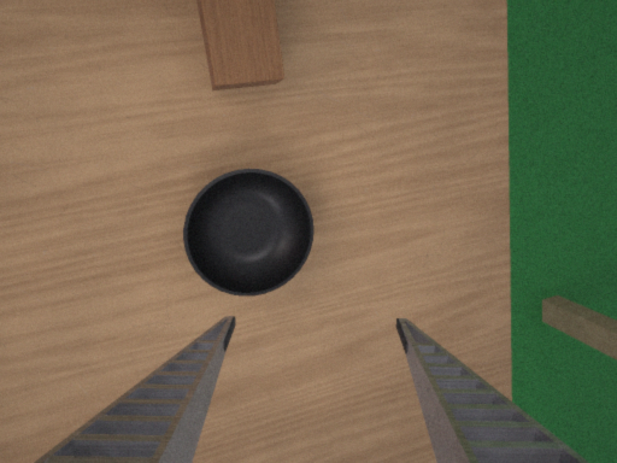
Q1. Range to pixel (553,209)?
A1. 158.9 cm

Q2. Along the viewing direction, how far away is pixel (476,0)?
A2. 37.9 cm

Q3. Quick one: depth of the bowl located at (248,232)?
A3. 36.1 cm

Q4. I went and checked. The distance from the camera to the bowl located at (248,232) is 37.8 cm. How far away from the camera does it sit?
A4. 37.8 cm

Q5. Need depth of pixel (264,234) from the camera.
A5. 38.3 cm

